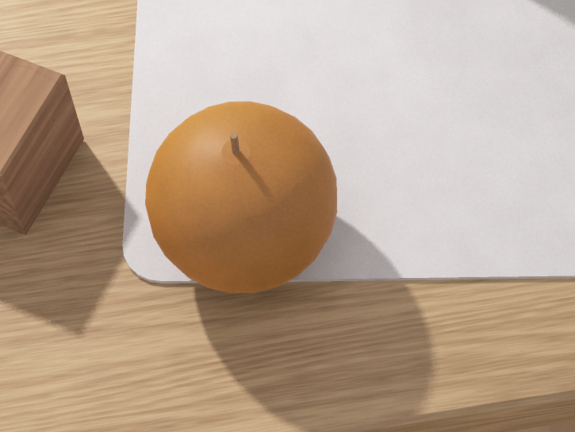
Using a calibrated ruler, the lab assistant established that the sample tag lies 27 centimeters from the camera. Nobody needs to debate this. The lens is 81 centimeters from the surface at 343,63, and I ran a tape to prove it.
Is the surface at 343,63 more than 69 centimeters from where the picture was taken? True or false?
true
